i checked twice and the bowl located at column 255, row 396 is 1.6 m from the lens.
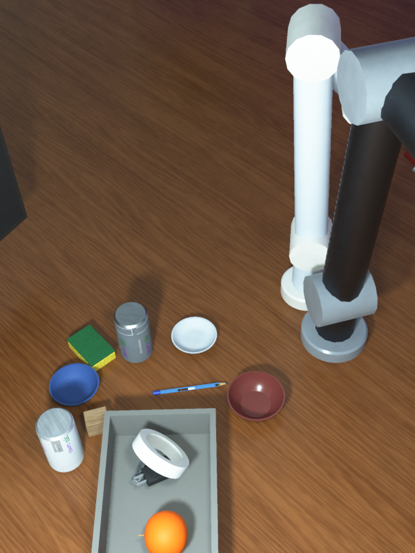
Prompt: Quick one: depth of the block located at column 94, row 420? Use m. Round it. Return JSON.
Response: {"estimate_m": 1.5}

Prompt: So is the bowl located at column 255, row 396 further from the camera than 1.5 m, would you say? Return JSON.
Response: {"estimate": true}

